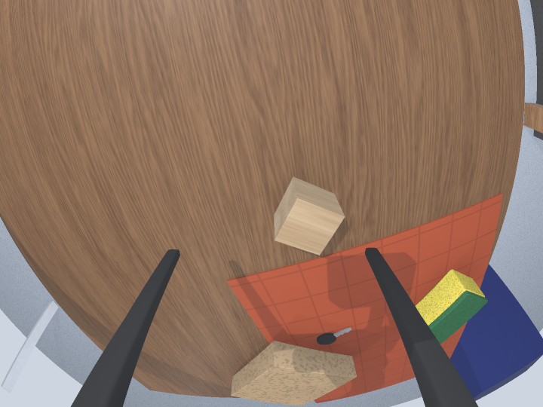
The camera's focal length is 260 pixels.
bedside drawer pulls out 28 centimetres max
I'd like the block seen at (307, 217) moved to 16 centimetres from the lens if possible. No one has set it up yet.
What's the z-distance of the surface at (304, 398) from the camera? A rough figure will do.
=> Maybe 31 centimetres.
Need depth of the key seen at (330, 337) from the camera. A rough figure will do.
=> Depth: 27 centimetres.
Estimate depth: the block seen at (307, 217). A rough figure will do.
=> The camera is 15 centimetres from the block seen at (307, 217).
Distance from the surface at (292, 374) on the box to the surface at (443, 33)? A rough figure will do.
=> About 36 centimetres apart.
